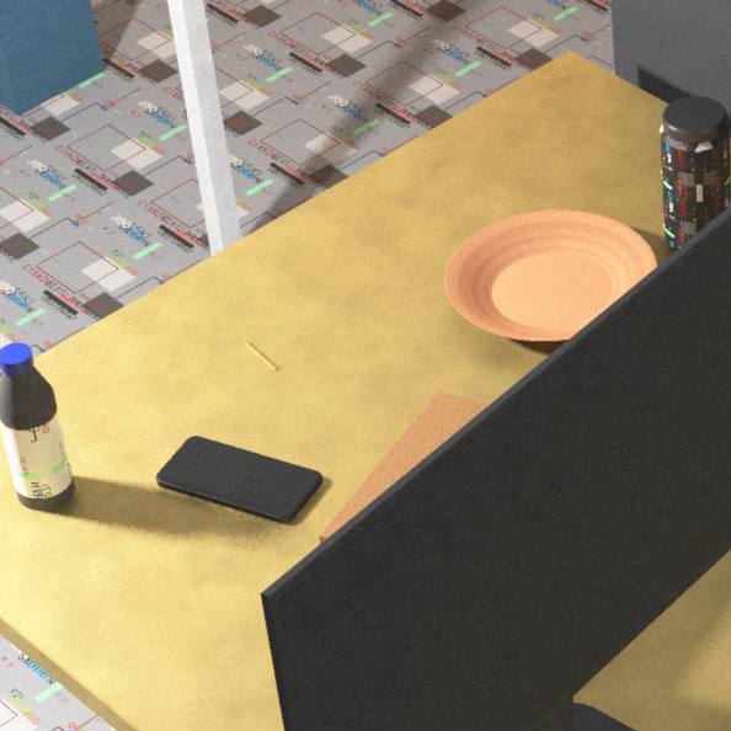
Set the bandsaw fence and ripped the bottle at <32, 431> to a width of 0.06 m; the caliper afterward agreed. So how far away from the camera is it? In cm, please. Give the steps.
Real size = 6.0 cm, as given
Edge pixels: (3, 432), (59, 419)
Size in the image = √((59 − 3)² + (432 − 419)²) = 57 px
Focal length ≈ 3000 px
Distance from the camera = focal length × real size ÷ size in the image = 3000 × 6.0 ÷ 57 = 315.8 cm
